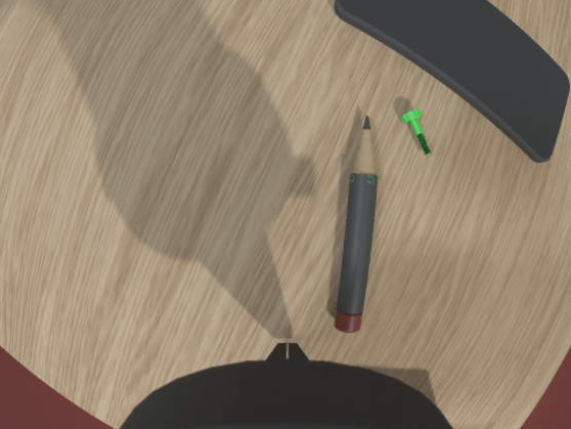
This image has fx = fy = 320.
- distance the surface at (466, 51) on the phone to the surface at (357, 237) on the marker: 11 cm
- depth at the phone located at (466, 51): 12.9 cm
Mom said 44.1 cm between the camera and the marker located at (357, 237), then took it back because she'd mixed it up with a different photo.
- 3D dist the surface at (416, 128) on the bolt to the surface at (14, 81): 23.3 cm
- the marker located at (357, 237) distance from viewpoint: 13 cm
